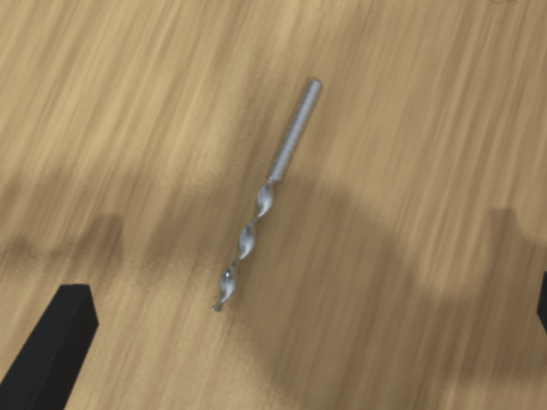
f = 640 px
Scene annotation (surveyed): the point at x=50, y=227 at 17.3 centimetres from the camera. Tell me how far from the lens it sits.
17.3 centimetres.
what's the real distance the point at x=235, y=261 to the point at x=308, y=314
2.3 centimetres.
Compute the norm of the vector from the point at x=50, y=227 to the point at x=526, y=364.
12.6 centimetres.
